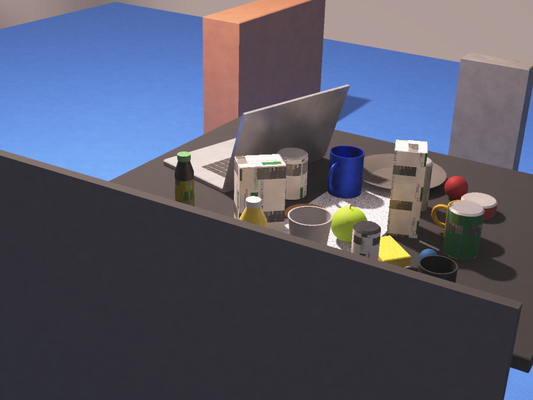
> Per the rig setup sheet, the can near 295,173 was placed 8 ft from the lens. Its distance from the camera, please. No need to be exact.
8 ft
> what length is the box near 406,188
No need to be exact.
1 ft
